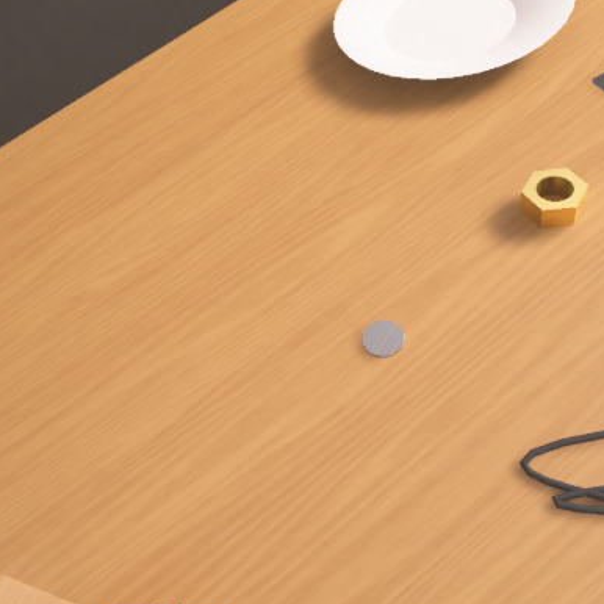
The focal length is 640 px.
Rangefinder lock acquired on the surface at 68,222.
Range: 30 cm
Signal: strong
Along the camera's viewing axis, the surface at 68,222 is 30 cm out.
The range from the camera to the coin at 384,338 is 23 cm.
